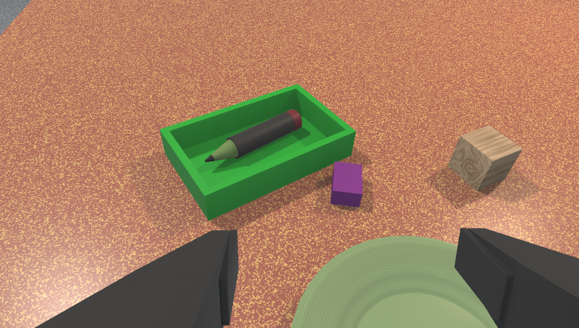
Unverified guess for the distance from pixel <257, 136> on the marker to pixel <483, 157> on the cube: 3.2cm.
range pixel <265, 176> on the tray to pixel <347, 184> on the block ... 6cm
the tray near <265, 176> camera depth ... 27.9cm
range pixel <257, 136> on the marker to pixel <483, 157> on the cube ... 17.1cm
